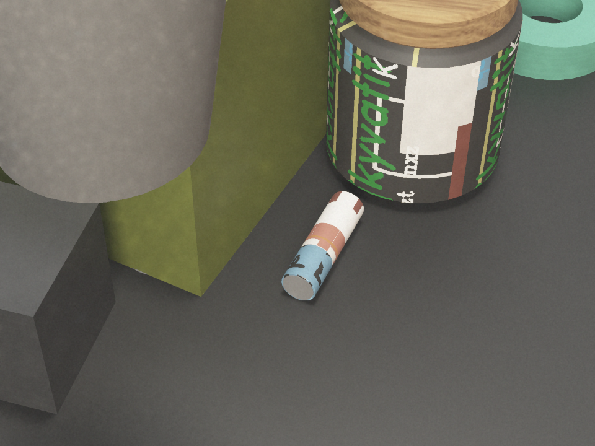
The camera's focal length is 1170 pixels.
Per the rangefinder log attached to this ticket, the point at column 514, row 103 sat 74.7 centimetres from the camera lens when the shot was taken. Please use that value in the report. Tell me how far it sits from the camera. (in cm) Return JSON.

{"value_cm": 74.7}

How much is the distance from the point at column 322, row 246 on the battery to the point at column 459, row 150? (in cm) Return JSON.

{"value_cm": 9.4}

